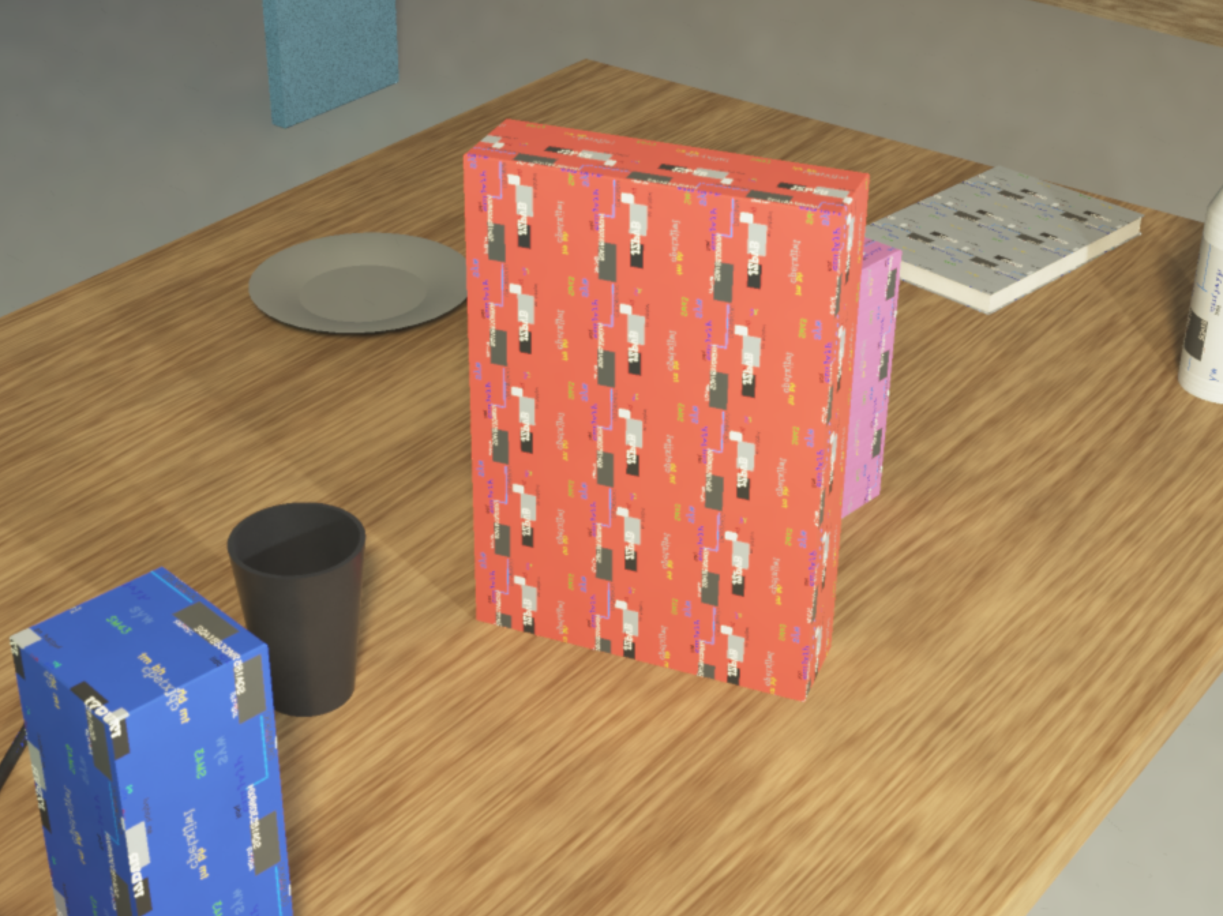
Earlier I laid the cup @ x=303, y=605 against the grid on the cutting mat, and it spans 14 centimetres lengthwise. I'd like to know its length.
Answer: 14 centimetres
